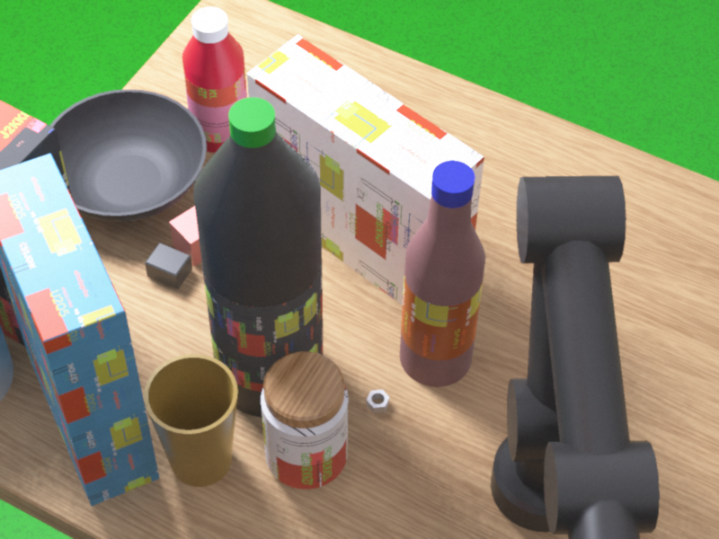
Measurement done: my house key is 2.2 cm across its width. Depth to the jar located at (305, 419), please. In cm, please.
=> Estimated at 105.6 cm.
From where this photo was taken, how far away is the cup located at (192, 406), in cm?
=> Close to 113.7 cm.
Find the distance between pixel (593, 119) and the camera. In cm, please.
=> About 247.6 cm.
